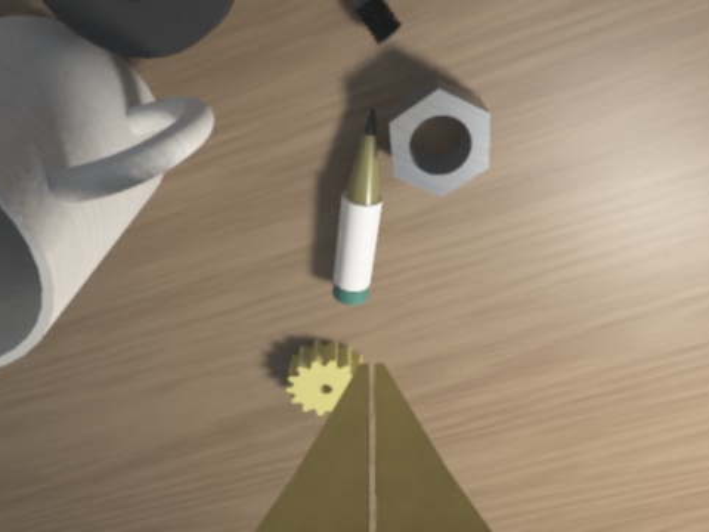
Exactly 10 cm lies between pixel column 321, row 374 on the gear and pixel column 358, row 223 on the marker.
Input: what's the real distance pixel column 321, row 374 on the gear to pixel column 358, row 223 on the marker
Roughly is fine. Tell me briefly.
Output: Straight line: 10 cm.
